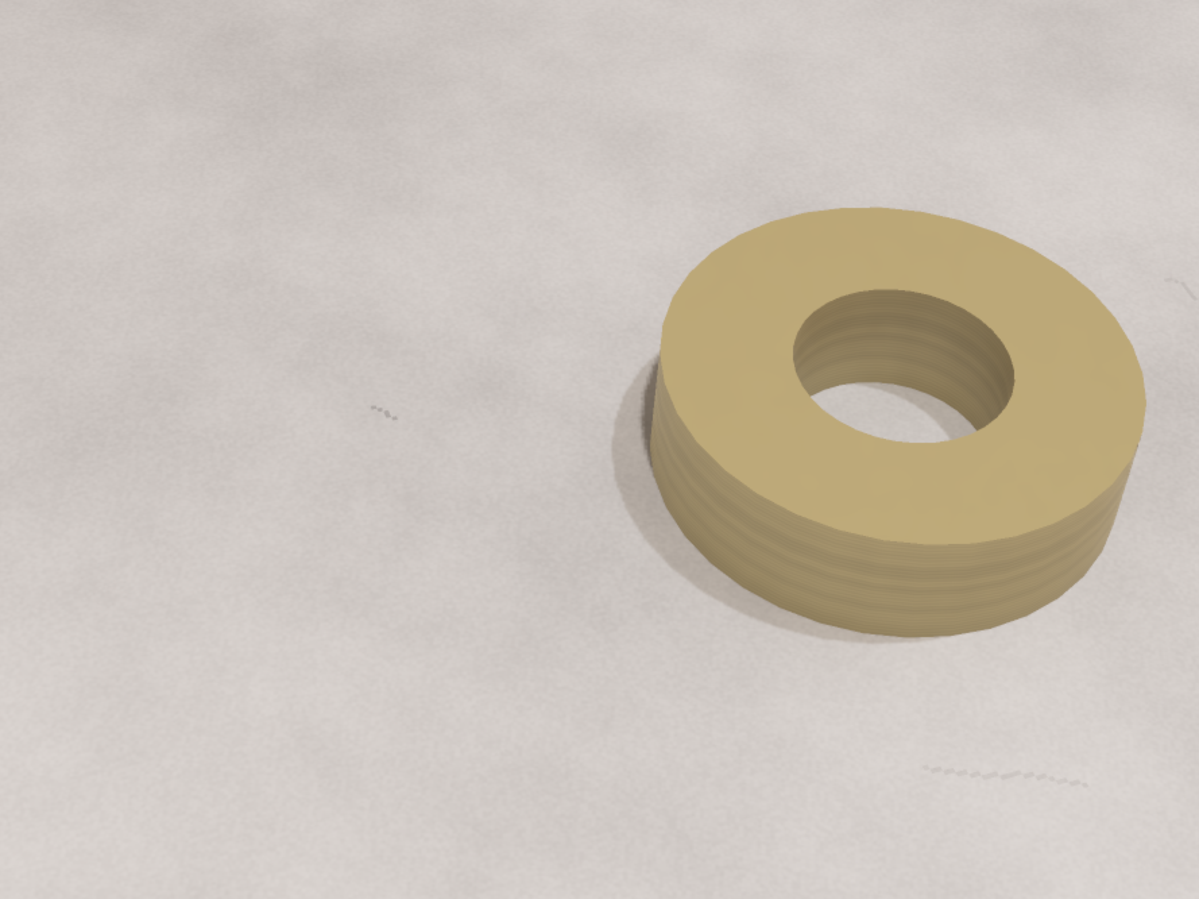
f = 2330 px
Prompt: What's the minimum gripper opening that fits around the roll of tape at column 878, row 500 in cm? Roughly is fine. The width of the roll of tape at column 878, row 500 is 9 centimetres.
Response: 9

